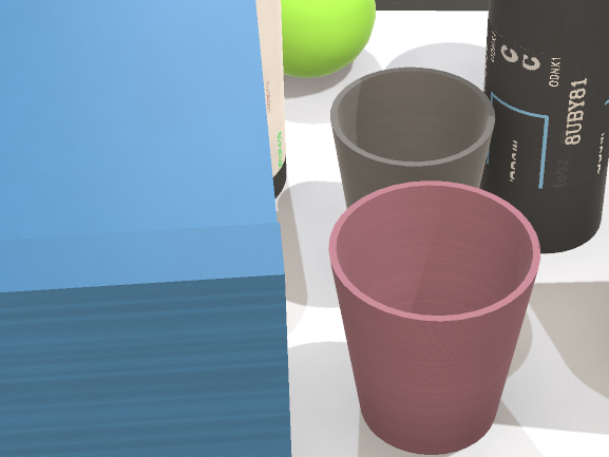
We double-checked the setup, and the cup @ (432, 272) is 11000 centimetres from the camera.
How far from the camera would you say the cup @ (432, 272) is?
It looks closer to 71.1 centimetres, so I'd double-check that 11000 centimetres.
